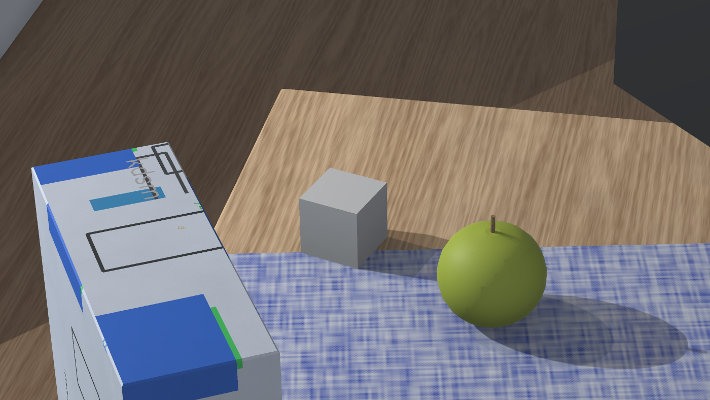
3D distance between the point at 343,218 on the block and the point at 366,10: 174.4 cm
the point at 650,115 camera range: 267.4 cm
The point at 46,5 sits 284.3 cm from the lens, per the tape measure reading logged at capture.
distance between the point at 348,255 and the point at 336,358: 8.5 cm
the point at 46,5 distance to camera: 284.3 cm
